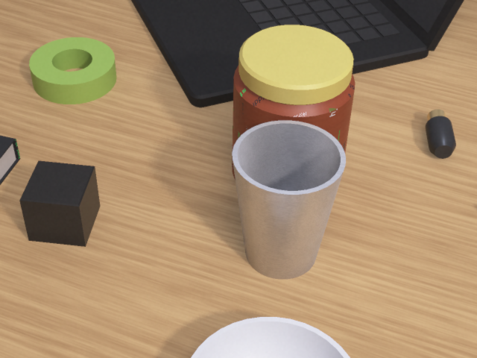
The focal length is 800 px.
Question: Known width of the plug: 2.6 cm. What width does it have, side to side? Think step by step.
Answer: Physical size = 2.6 cm (given)
No estimate is needed, so the answer is 2.6 cm.
